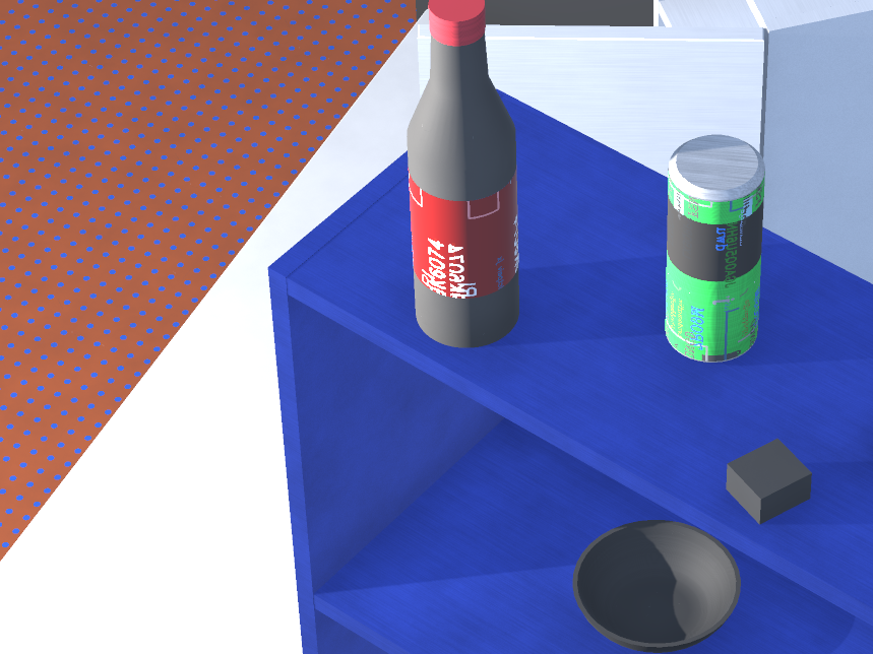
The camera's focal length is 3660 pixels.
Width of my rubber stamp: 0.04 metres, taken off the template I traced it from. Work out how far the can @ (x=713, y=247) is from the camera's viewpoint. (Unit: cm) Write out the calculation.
Physical size ≈ 5.2 cm
Opposite edges: (666, 247), (760, 249)
Size in the image = sqrt((760 - 666)^2 + (249 - 247)^2) = 94 px
Depth = focal length * physical size / size in the image = 3660 * 5.2 / 94 = 202.5 cm
